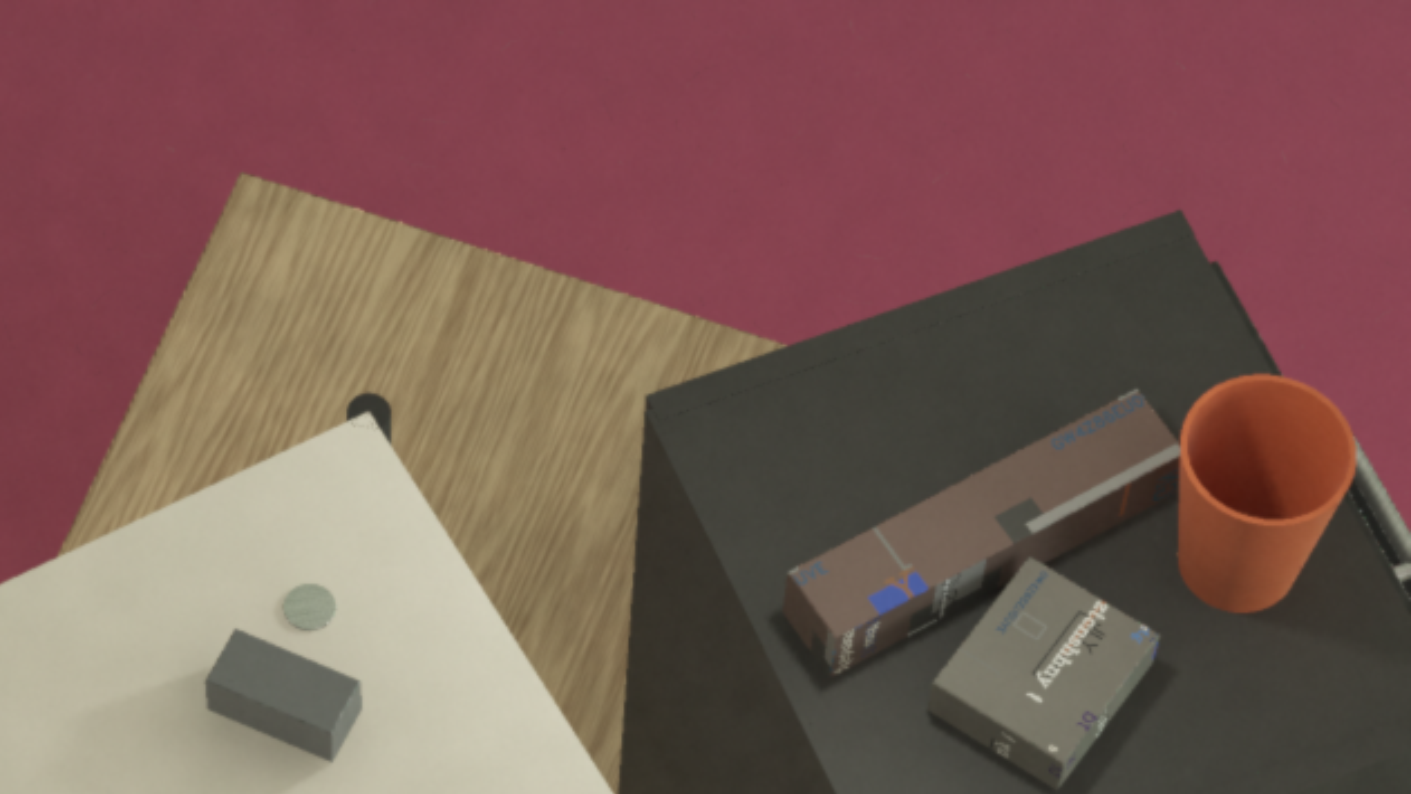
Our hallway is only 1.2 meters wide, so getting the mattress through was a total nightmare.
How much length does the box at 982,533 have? 0.21 meters.
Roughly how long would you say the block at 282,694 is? 0.07 meters.
